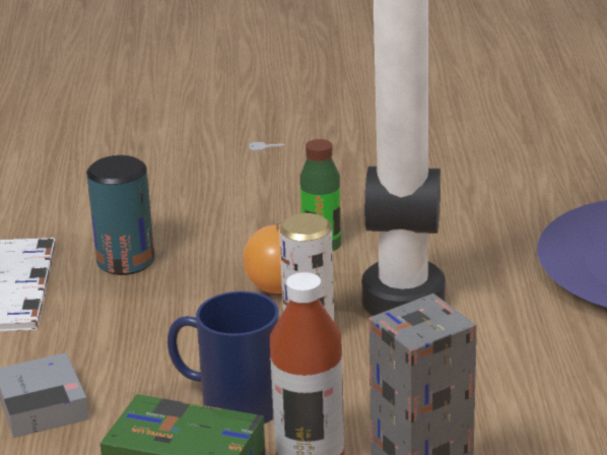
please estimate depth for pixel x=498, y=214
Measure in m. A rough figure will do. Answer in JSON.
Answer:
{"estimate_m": 1.9}
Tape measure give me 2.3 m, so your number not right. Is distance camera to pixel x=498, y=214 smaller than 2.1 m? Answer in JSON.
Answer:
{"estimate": false}
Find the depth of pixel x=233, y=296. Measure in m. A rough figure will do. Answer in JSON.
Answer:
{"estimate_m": 1.9}
